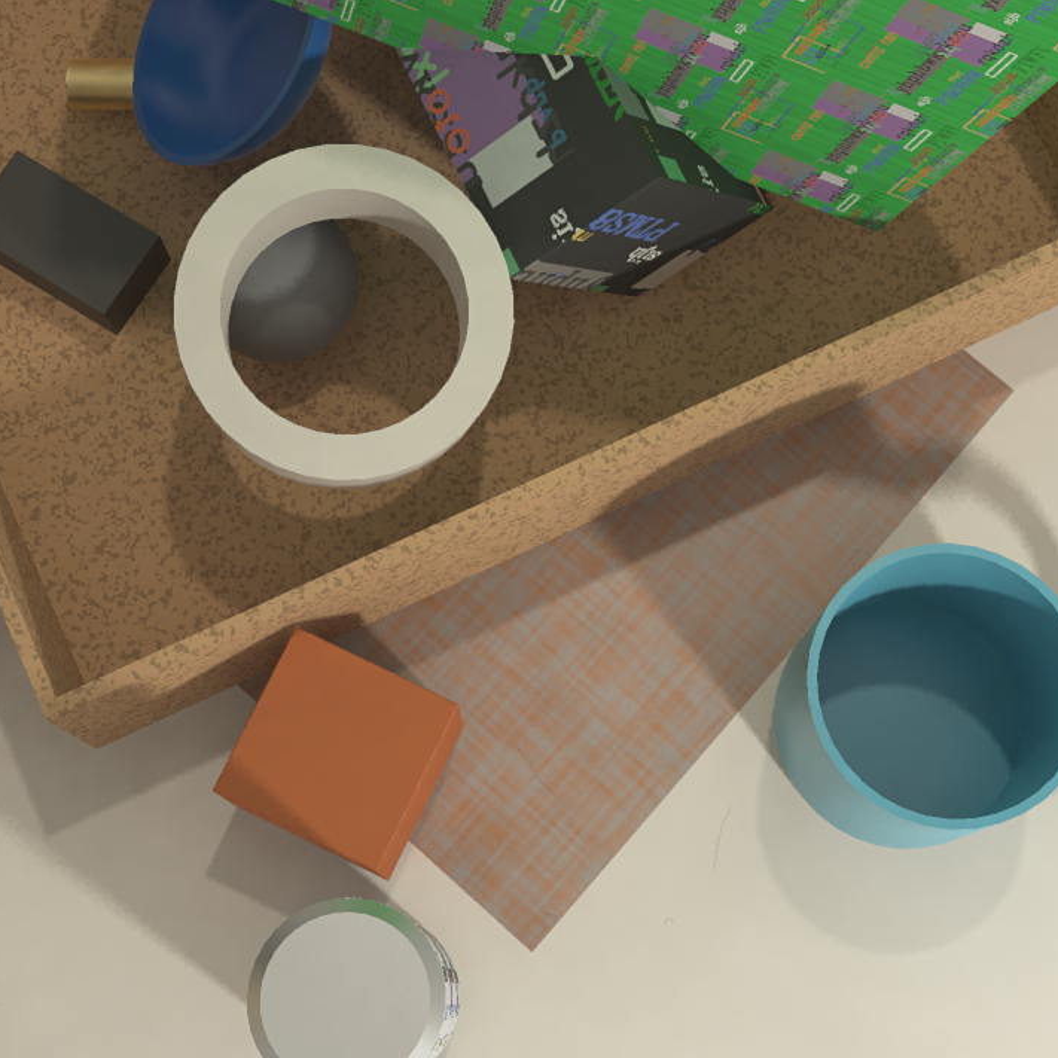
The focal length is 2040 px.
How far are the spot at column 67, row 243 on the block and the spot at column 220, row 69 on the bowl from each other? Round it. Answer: About 8 centimetres.
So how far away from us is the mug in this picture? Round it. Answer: About 69 centimetres.
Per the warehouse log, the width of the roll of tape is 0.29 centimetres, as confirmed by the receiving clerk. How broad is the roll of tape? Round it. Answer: 0.29 centimetres can't be right. It looks like about 10 centimetres.
